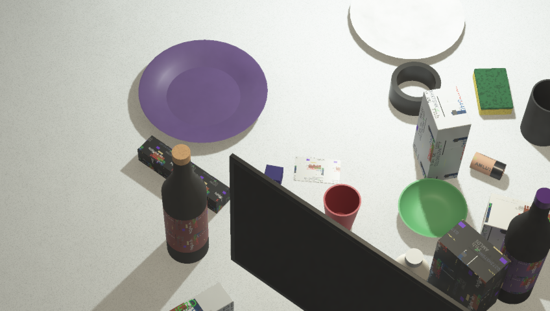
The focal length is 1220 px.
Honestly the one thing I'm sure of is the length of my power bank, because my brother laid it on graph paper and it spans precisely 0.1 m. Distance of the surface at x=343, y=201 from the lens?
2.21 m

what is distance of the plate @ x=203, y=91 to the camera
2.39 m

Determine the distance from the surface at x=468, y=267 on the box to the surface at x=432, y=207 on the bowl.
0.26 m

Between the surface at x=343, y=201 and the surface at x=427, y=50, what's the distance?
0.41 m

